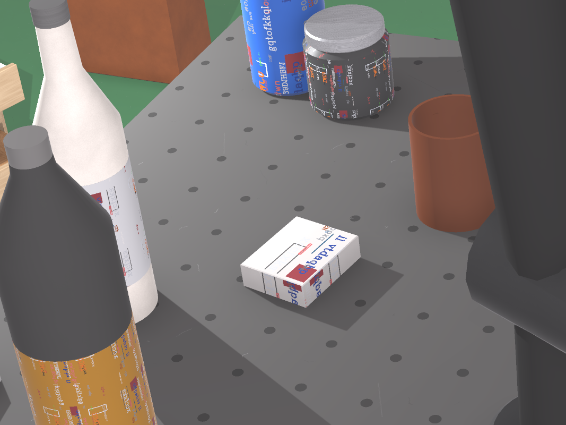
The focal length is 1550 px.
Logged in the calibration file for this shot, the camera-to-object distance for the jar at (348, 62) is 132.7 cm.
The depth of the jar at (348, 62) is 132.7 cm.
